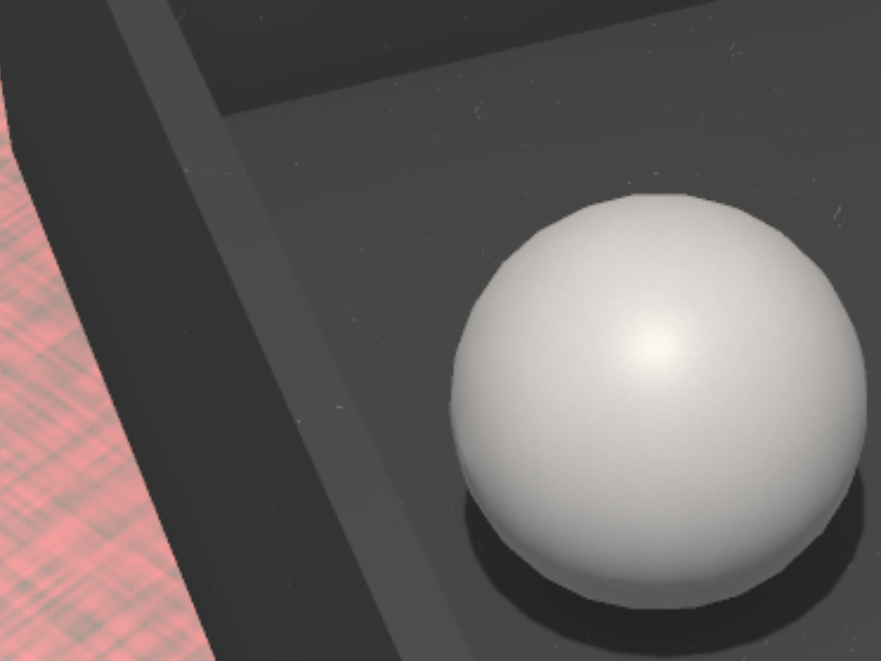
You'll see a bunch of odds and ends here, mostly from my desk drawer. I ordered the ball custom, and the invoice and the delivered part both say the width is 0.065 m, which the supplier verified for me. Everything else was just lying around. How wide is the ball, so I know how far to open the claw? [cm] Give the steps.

Real span = 6.5 cm (given)
There's nothing to calculate: the width is 6.5 cm.
